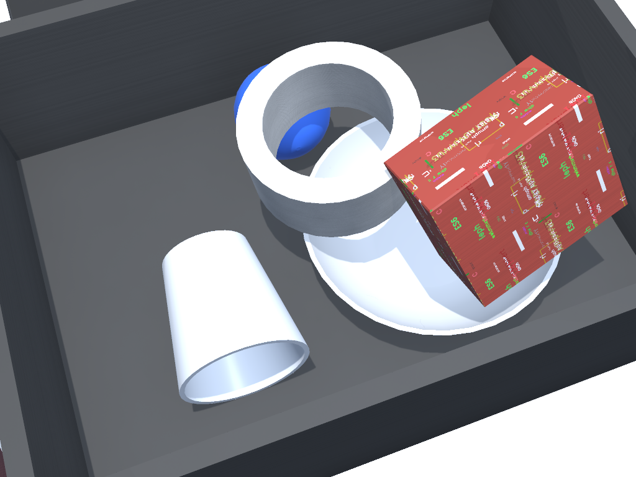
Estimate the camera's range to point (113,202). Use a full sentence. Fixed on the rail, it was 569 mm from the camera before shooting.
The camera is separated from point (113,202) by 569 mm.
